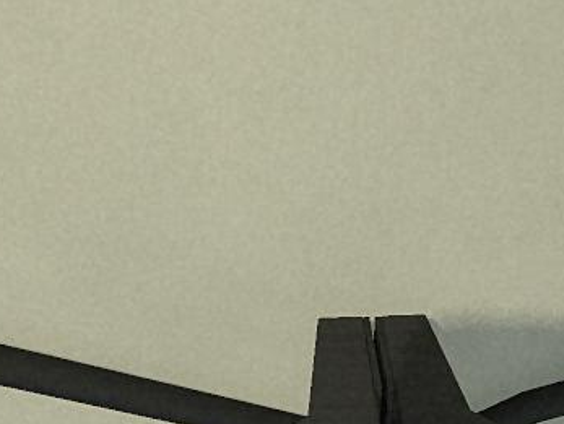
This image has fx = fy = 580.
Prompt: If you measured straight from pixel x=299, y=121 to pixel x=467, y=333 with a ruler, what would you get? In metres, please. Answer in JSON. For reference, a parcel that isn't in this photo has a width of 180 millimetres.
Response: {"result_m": 0.047}

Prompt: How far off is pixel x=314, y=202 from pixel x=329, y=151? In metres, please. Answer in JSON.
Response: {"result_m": 0.008}

